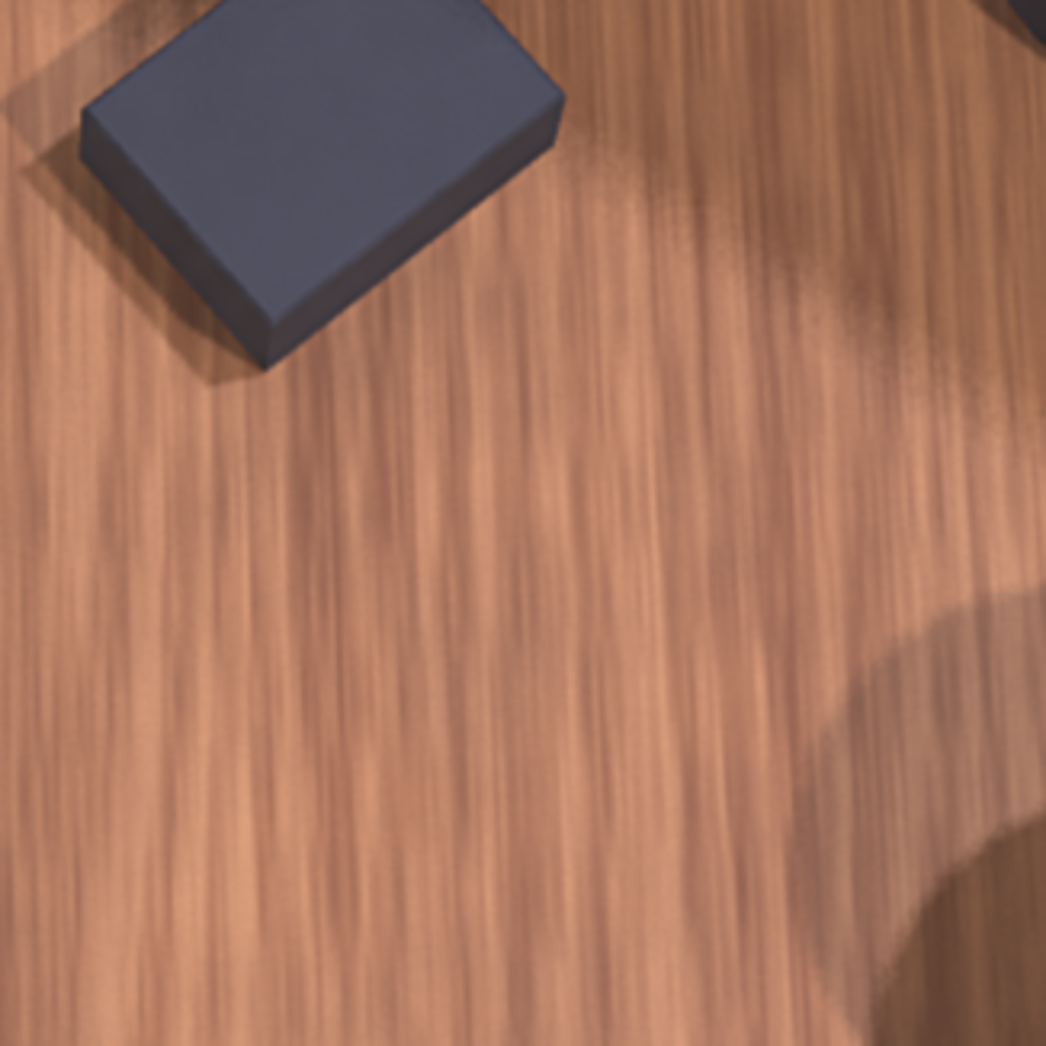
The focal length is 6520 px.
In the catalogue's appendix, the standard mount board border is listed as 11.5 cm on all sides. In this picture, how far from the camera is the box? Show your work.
Physical size ≈ 6.6 cm
Edge pixels: (162, 249), (477, 1)
Size in pixels = √((477 − 162)² + (249 − 1)²) = 401 px
Depth = focal length × physical size / size in pixels = 6520 × 6.6 / 401 = 107.3 cm
